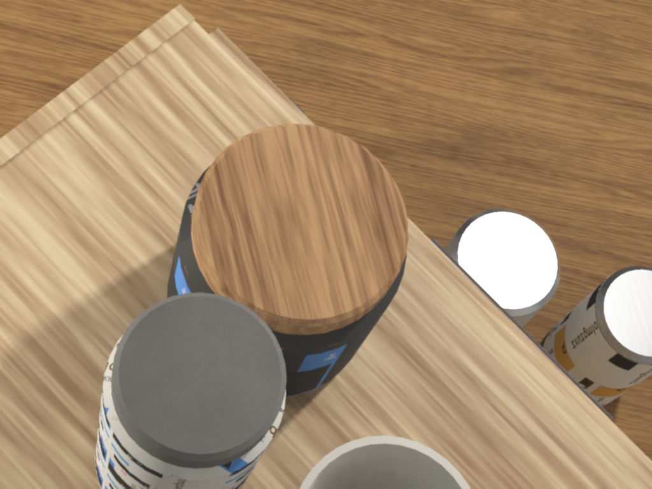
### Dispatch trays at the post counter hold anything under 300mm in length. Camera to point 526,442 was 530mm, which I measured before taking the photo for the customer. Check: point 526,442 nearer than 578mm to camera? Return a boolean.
True

